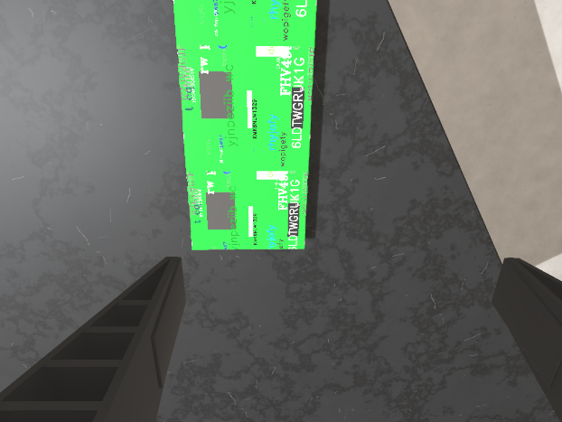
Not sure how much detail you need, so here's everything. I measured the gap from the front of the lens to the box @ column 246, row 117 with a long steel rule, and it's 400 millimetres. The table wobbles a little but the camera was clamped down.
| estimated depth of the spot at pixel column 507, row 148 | 1204 millimetres. |
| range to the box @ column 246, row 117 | 400 millimetres. |
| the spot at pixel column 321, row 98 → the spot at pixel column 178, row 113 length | 136 millimetres. |
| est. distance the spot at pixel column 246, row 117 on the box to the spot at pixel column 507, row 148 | 1036 millimetres. |
